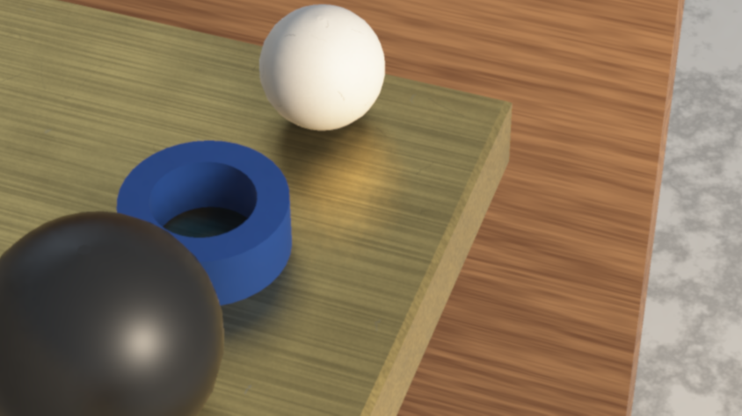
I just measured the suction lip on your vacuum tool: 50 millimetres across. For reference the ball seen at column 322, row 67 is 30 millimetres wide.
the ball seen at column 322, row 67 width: 30 millimetres
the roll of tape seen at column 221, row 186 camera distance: 448 millimetres
